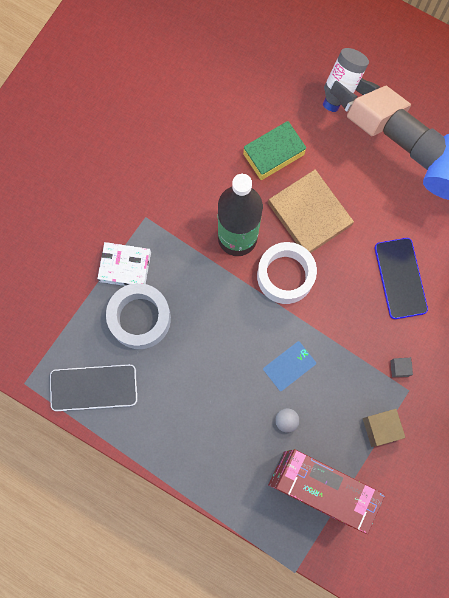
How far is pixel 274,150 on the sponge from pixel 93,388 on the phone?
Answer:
1.8 feet
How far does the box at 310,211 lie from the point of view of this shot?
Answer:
5 feet
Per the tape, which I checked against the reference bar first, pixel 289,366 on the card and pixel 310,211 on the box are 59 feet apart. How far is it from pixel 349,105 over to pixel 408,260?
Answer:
1.1 feet
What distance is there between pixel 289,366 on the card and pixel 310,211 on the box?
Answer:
It looks closer to 1 foot, so I'd double-check that 59 feet.
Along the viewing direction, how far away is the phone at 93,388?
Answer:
4.8 feet
